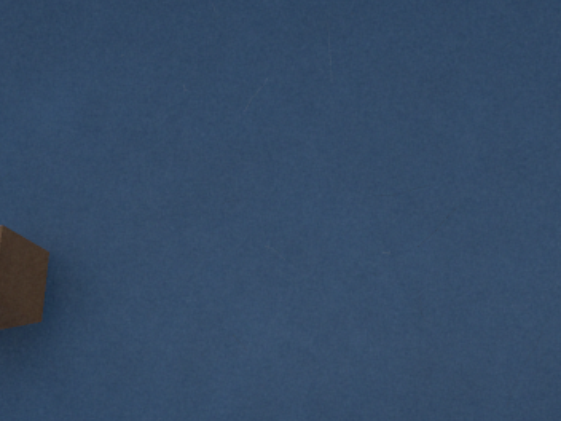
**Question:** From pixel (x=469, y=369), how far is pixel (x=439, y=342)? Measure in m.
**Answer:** 0.01

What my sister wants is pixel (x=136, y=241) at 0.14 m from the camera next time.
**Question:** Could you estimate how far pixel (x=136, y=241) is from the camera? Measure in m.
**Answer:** 0.21

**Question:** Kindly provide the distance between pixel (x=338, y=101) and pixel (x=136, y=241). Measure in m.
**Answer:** 0.09

